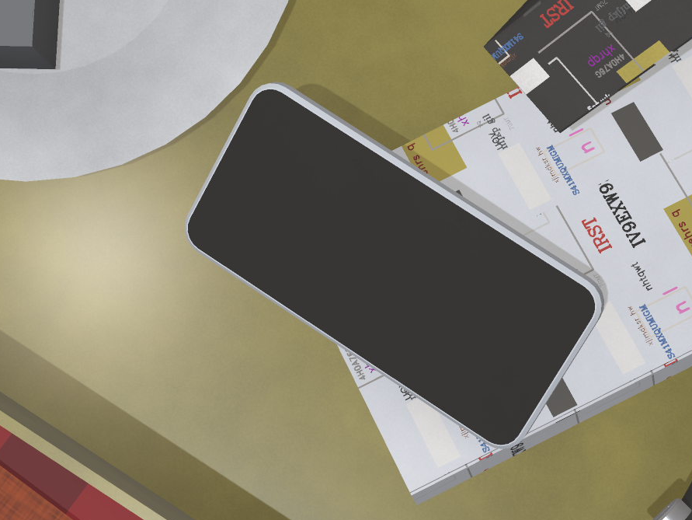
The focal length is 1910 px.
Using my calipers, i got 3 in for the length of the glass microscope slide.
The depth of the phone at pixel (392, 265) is 28 in.
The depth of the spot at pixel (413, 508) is 31 in.
